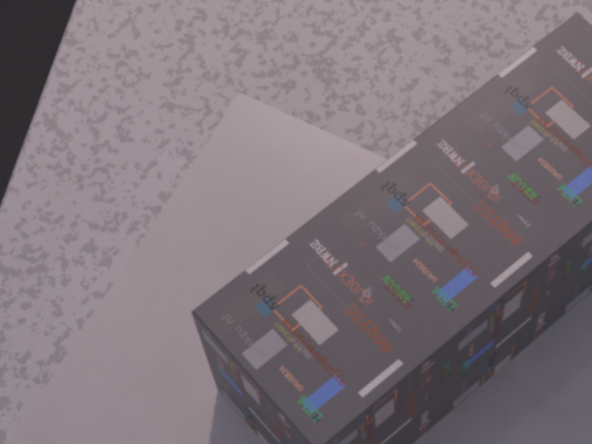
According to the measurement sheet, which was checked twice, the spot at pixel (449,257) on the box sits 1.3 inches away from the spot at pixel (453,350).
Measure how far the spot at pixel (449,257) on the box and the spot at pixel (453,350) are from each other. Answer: 1.3 inches
